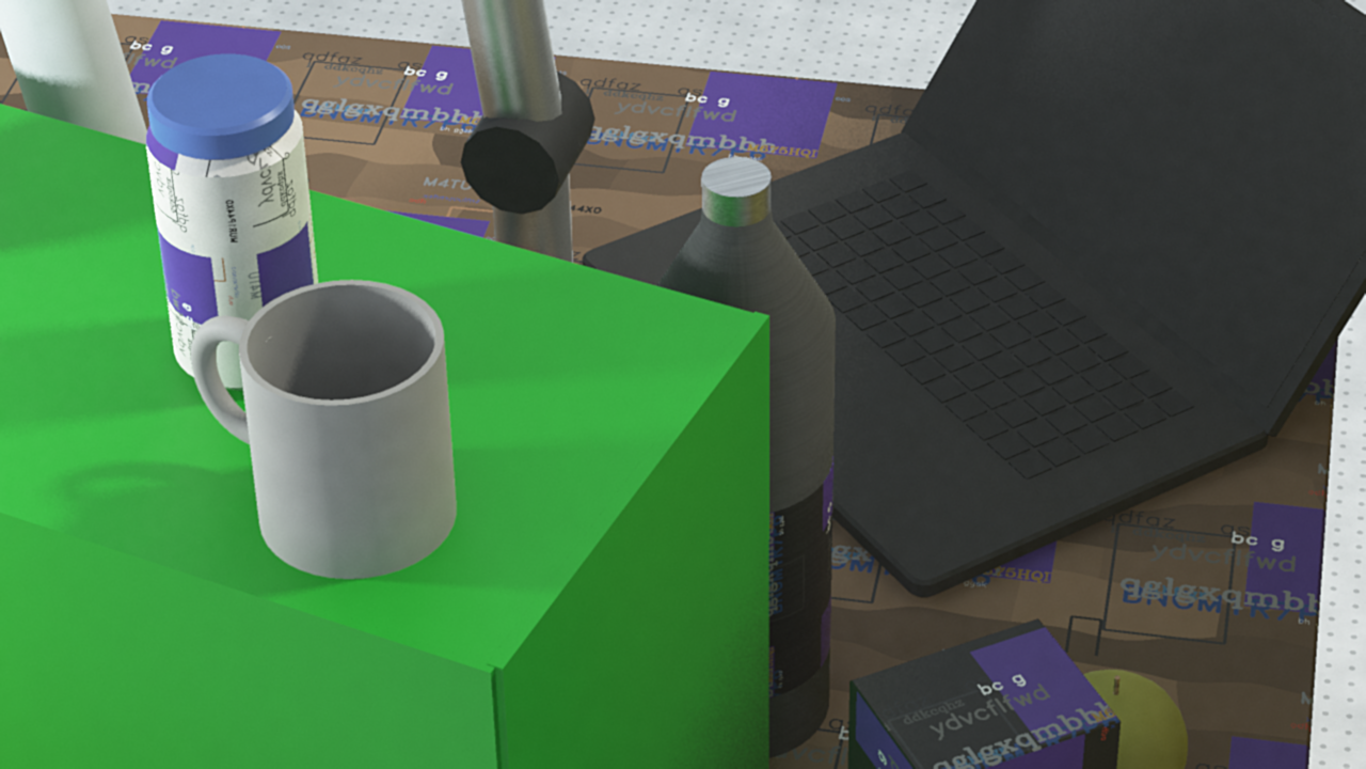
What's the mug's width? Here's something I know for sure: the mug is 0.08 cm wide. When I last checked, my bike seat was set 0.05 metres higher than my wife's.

Roughly 0.08 metres. The 0.08 cm figure must have the wrong number or unit.

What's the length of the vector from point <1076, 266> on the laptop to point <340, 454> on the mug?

0.74 metres

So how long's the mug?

0.11 metres

